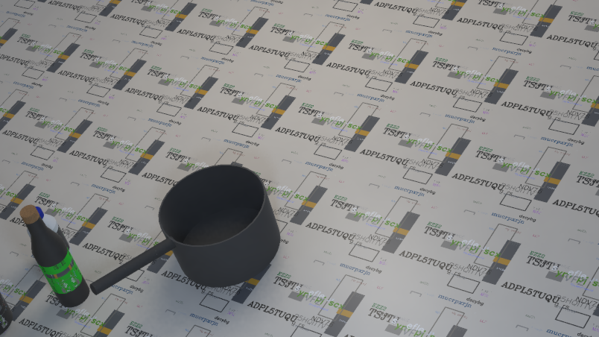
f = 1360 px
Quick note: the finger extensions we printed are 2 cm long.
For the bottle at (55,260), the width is 6 cm.
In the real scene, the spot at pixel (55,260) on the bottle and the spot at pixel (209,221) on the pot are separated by 31 cm, point to point.
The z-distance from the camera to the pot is 256 cm.
